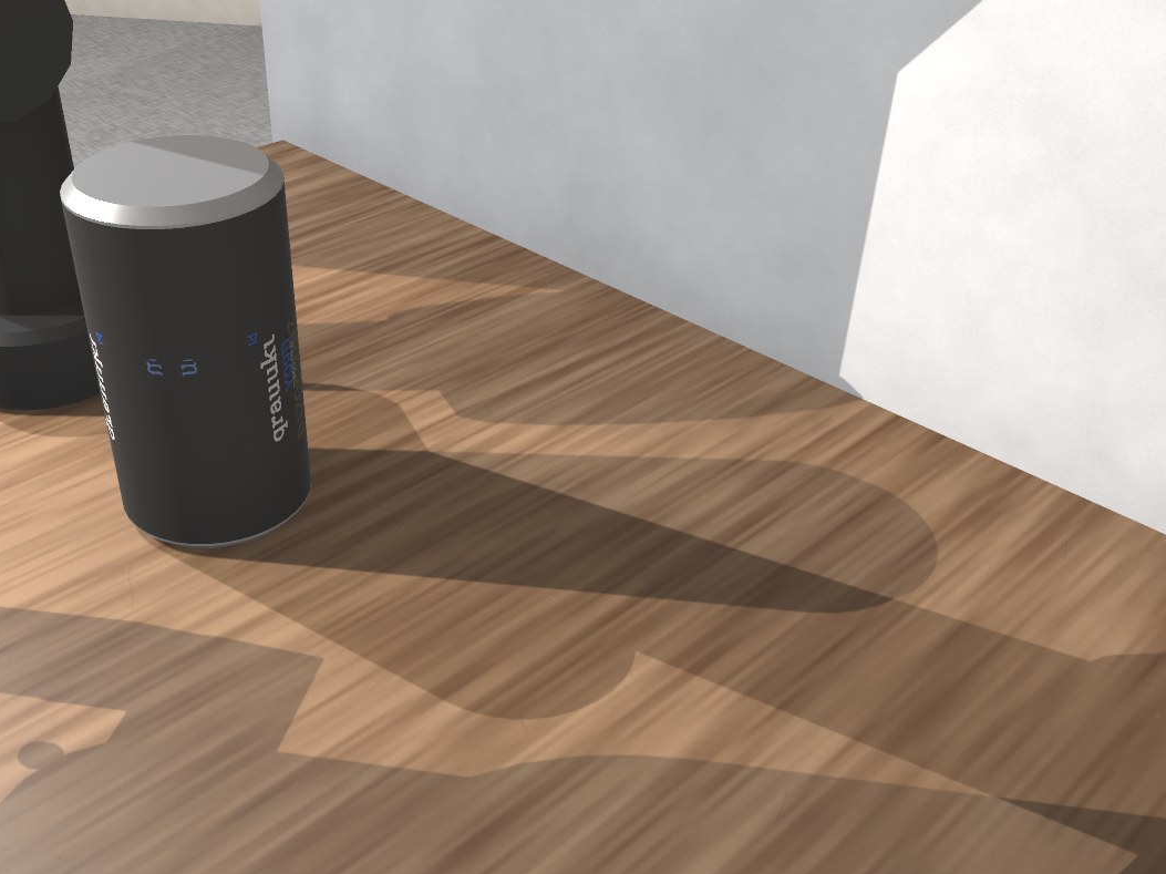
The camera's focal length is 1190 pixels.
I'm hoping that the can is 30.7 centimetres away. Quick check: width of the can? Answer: 6.3 centimetres
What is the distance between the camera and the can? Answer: 35.3 centimetres
